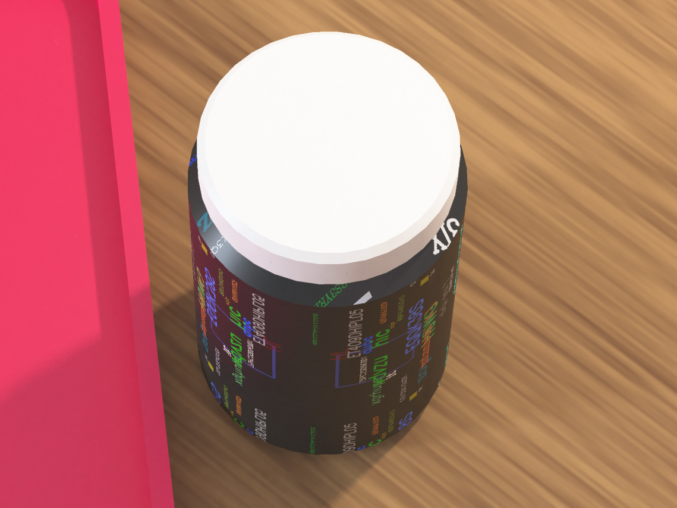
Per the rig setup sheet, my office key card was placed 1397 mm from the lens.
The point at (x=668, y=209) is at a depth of 844 mm.
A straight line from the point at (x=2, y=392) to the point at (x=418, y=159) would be 161 mm long.
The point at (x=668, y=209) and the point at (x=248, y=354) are 150 mm apart.
